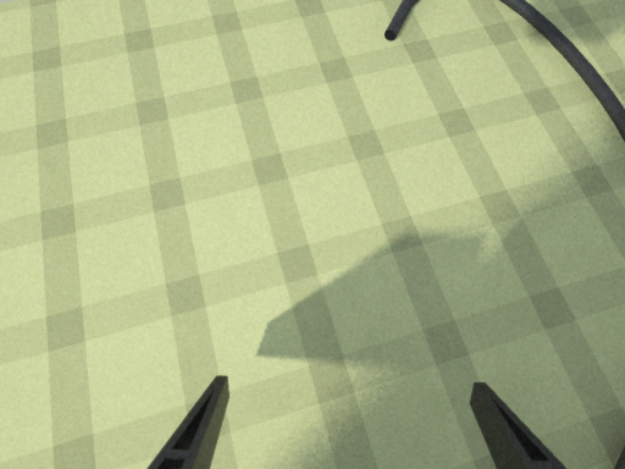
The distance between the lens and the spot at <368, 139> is 16.6 cm.
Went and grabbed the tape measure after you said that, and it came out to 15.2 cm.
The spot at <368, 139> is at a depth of 15.2 cm.
